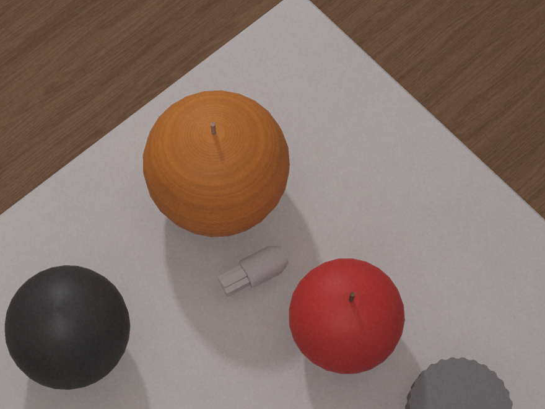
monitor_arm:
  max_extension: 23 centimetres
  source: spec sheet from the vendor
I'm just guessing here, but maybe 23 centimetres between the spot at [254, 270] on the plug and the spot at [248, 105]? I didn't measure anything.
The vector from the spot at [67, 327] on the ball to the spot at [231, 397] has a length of 10.7 centimetres.
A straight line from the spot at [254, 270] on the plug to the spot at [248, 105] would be 9.4 centimetres long.
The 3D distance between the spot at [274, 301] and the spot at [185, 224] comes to 7.1 centimetres.
